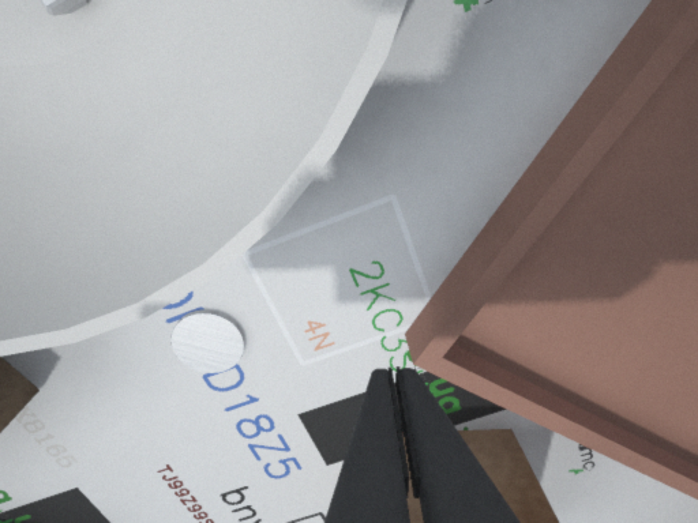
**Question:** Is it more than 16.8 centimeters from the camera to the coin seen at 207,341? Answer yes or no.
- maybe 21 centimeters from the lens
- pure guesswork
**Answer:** No

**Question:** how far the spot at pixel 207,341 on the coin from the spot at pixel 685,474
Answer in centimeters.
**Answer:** 15.8 centimeters

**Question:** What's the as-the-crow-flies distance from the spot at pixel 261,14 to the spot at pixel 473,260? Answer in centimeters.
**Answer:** 7.5 centimeters

